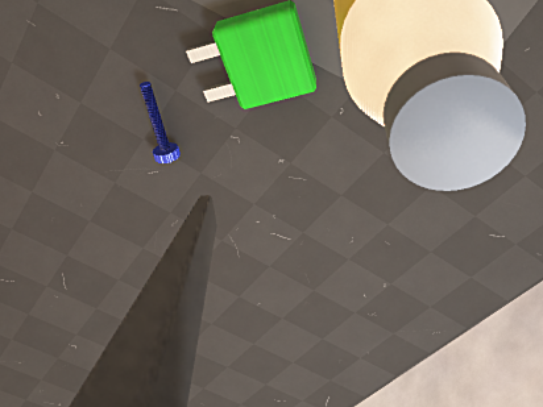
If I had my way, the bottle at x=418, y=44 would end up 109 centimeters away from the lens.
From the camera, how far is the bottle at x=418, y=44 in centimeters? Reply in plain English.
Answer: Roughly 12 centimeters from the viewpoint.
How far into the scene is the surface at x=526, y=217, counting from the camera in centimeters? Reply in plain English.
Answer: Close to 31 centimeters.
